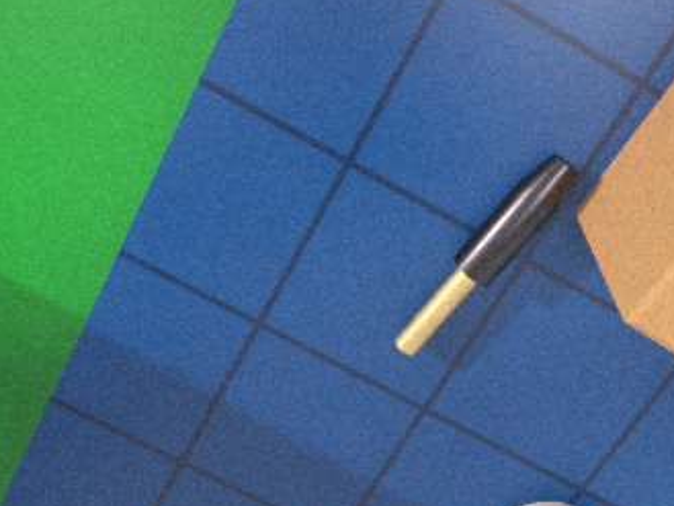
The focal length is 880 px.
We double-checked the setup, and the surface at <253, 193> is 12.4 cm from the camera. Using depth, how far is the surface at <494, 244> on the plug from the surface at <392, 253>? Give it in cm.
1.6

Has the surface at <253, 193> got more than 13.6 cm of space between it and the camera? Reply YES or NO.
NO

